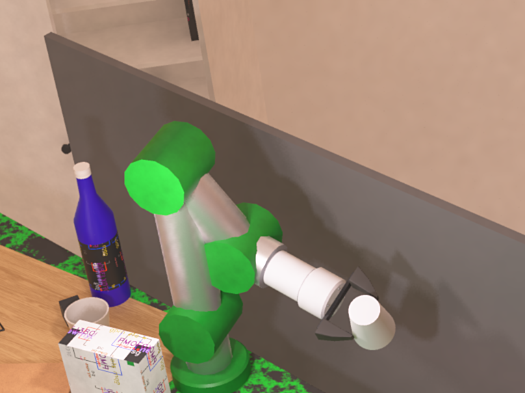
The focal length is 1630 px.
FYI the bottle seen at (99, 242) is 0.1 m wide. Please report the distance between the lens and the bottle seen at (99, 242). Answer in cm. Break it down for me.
Physical size ≈ 10.0 cm, as given
Endpoints: (77, 239), (116, 229)
Apparent size = √((116 − 77)² + (239 − 229)²) = 40 px
Depth = focal length × physical size / apparent size = 1630 × 10.0 / 40 = 407.5 cm
